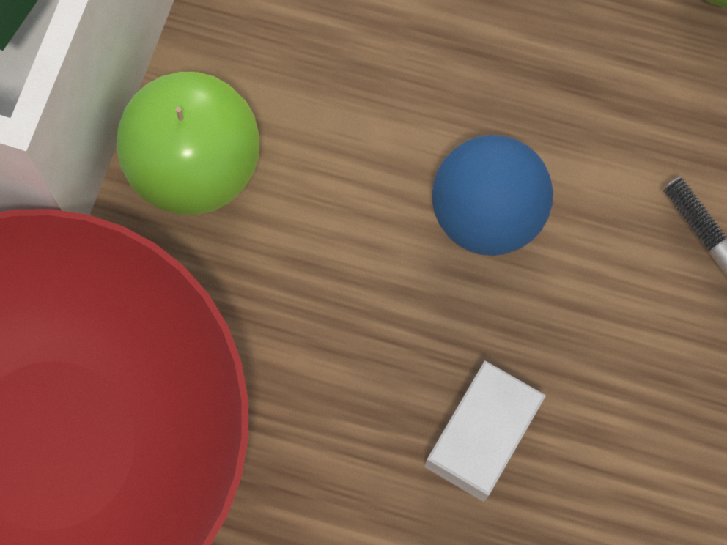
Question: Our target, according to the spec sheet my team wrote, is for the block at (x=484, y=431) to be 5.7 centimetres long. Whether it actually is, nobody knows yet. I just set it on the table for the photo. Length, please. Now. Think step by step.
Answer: Depth ≈ 64.8 cm
Edge pixels: (453, 484), (514, 378)
Apparent size = sqrt((514 - 453)^2 + (484 - 378)^2) = 122 px
Focal length ≈ 1420 px
Real size = depth * apparent size / focal length = 64.8 * 122 / 1420 = 5.6 cm
